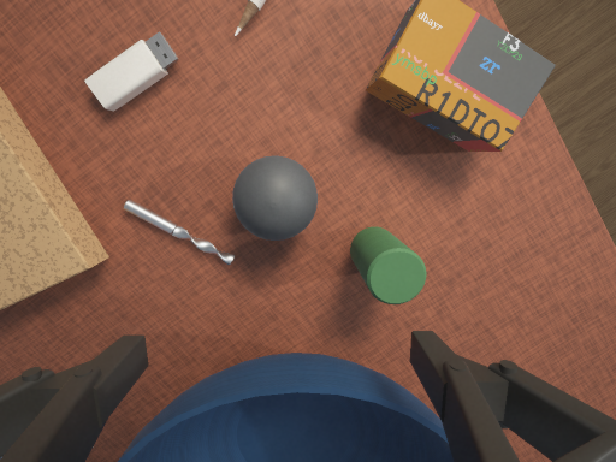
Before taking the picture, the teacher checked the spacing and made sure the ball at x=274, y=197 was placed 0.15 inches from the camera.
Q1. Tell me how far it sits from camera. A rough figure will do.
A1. Roughly 6 inches. The 0.15 inches figure must have the wrong number or unit.

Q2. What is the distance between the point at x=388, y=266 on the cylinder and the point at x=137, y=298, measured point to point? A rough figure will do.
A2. 6 inches

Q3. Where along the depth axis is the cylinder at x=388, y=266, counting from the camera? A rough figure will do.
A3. 6 inches

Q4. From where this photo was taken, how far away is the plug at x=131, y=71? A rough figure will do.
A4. 6 inches

